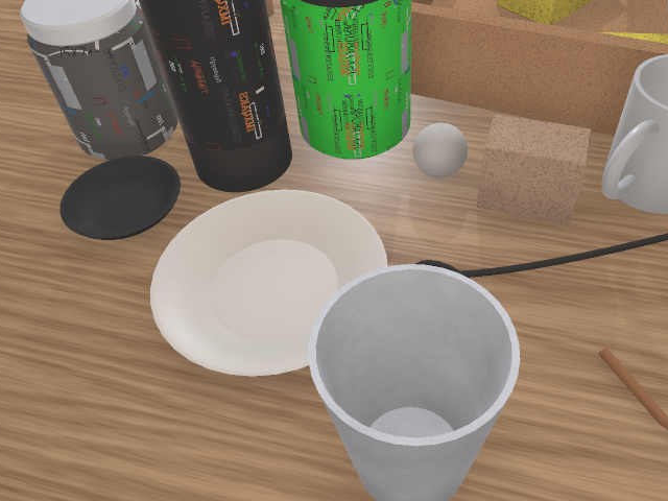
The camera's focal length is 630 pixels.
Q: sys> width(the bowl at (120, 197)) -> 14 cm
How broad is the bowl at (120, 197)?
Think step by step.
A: Actual size ~ 14.0 cm (given)
Answer: 14.0 cm
